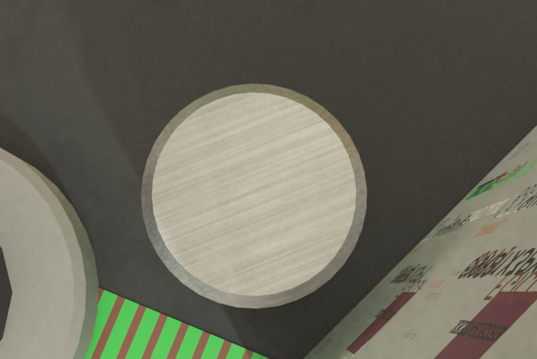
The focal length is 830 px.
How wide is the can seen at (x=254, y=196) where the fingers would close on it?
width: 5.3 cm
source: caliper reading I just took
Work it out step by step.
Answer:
Actual size ≈ 5.3 cm, as given
No estimate is needed, so the answer is 5.3 cm.
